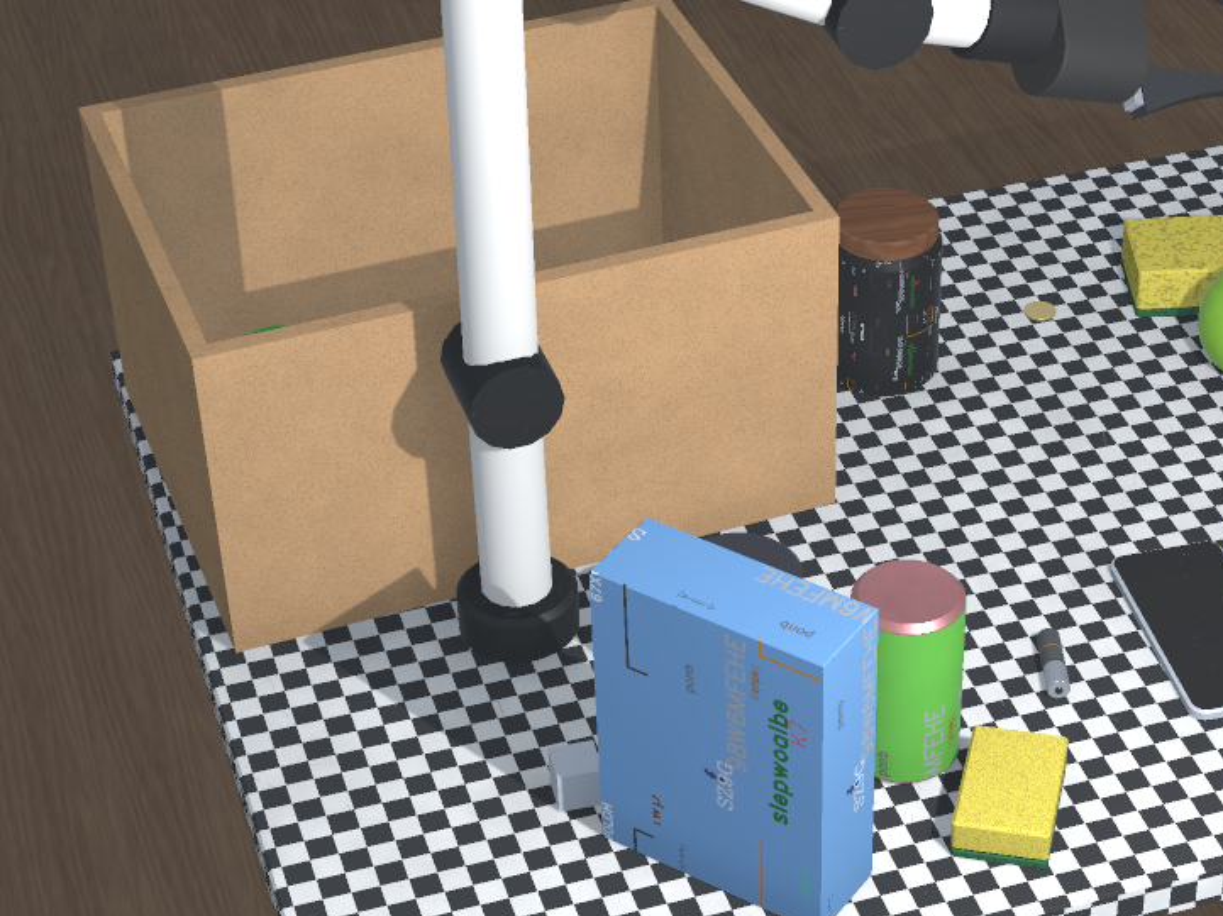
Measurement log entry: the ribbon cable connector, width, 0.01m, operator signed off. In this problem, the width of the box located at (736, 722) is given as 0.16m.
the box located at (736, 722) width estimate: 0.16m.
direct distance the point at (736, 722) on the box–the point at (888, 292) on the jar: 0.49m.
